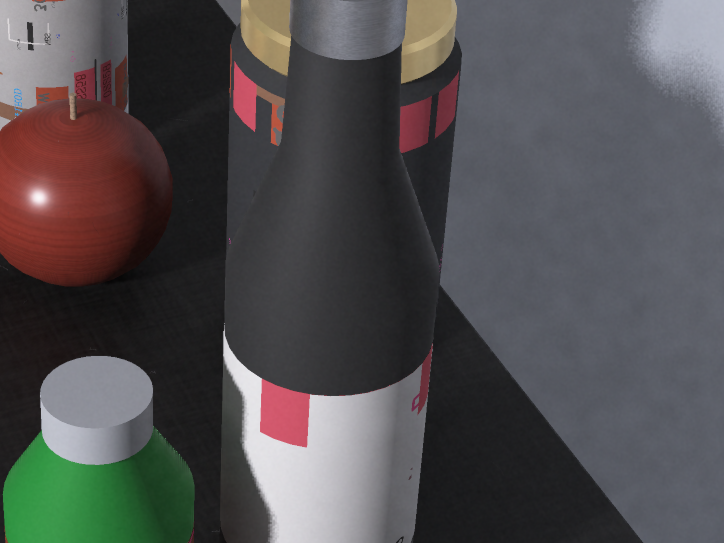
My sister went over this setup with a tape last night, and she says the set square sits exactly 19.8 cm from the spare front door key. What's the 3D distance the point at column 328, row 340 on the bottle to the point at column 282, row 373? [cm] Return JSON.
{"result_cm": 1.9}
